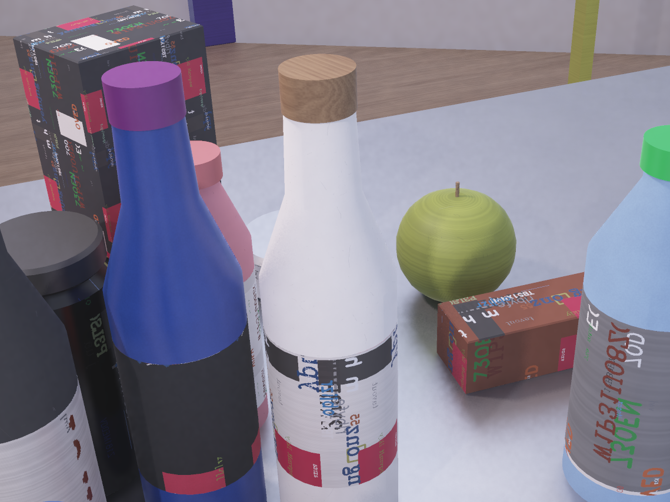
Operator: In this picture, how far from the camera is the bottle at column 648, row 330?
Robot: It's 0.392 m away.
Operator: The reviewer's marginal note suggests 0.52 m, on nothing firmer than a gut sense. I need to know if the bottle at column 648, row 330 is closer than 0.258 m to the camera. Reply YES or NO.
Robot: NO.
